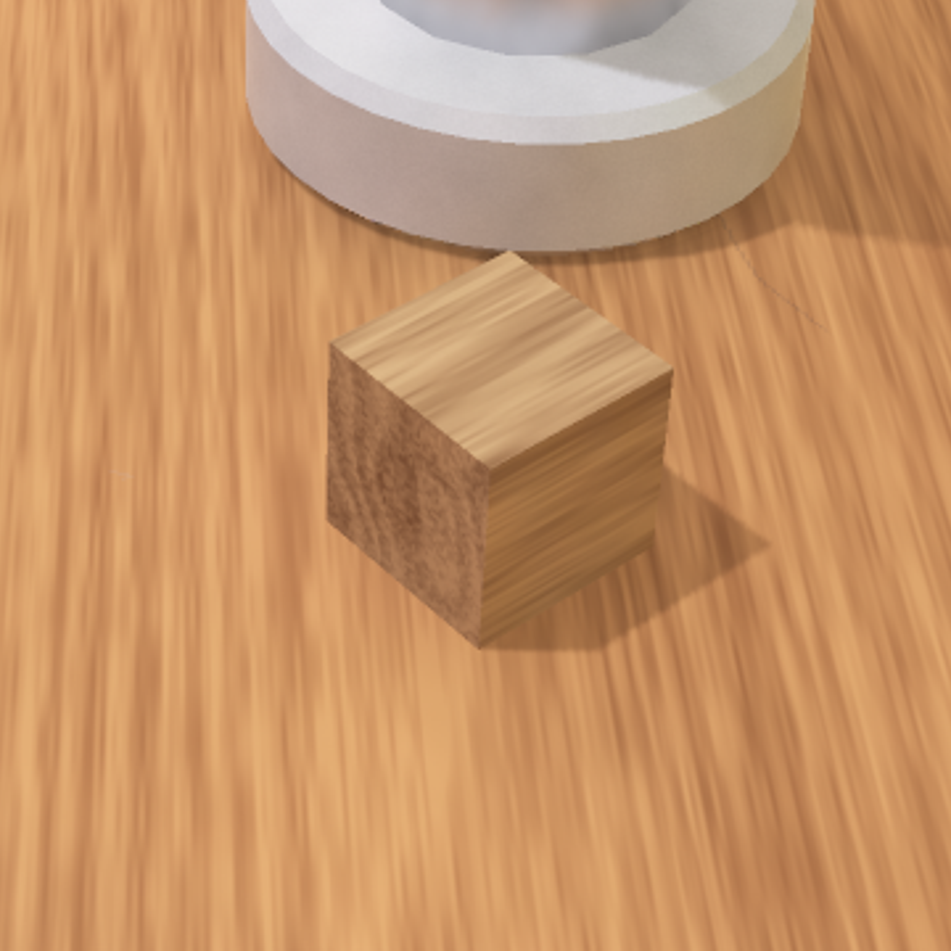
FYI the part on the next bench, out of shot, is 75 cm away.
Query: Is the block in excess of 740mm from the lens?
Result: no
